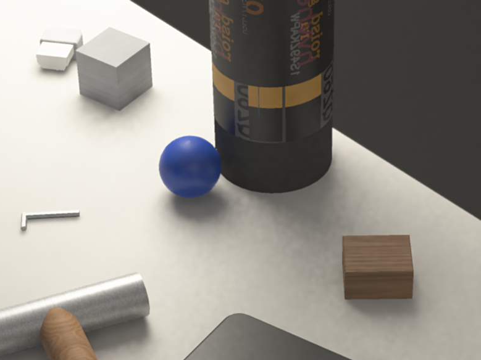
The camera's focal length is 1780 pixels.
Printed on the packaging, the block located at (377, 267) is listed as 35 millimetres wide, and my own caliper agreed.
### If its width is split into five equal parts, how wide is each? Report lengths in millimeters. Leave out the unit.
7

